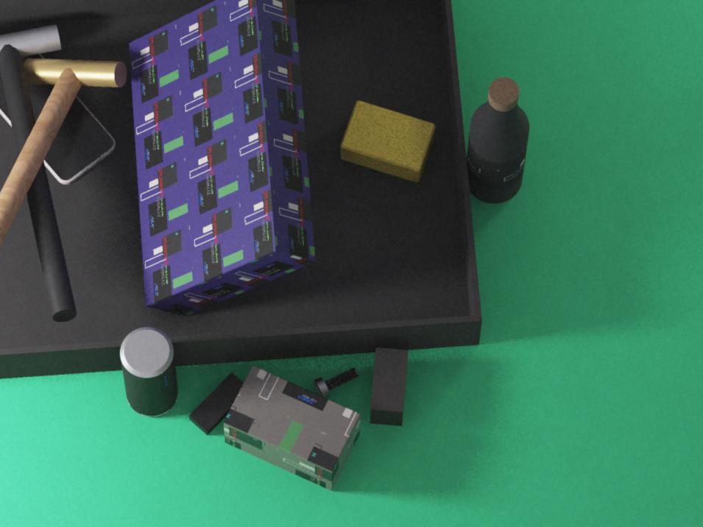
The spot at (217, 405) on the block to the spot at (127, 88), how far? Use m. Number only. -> 0.37
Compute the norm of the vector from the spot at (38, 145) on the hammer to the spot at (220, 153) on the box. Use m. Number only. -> 0.19
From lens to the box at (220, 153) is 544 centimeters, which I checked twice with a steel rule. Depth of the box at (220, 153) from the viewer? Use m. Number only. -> 5.44
